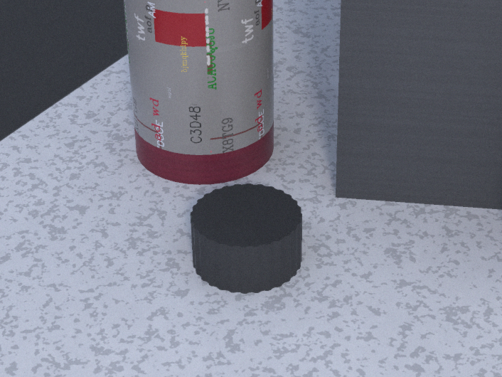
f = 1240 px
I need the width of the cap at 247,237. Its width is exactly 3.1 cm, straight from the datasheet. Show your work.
Actual span = 3.1 cm, as given
So the width is 3.1 cm.
